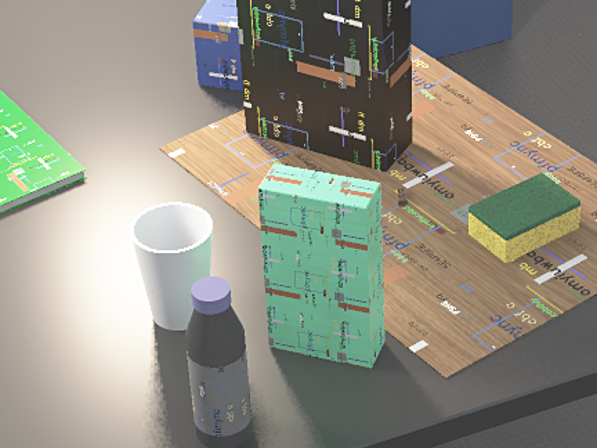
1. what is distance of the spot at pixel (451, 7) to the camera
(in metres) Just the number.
3.23
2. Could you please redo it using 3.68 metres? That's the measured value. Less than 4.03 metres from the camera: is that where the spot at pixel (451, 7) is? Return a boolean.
true
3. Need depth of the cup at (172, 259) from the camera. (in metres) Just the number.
1.87
